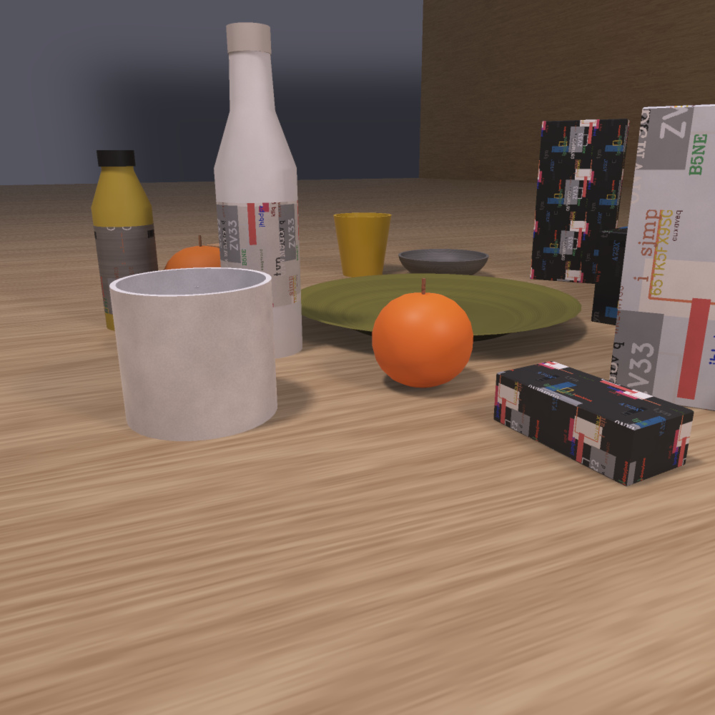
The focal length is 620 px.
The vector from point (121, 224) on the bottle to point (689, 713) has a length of 503 millimeters.
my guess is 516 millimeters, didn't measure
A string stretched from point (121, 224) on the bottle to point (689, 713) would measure 503 millimeters.
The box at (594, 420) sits 294 millimeters from the camera.
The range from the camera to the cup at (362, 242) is 779 millimeters.
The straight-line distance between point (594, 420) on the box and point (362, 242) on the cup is 526 millimeters.
